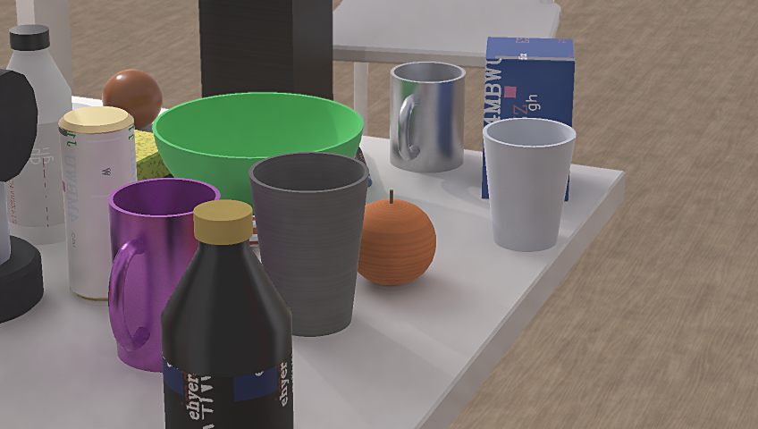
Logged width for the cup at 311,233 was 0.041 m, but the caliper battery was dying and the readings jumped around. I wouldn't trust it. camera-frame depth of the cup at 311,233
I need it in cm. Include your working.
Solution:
Real size ≈ 6.9 cm
Edges: (258, 244), (359, 244)
Size in the image = 359 - 258 = 101 px
Focal length ≈ 1670 px
Depth = focal length × real size / size in the image = 1670 × 6.9 / 101 = 114.1 cm
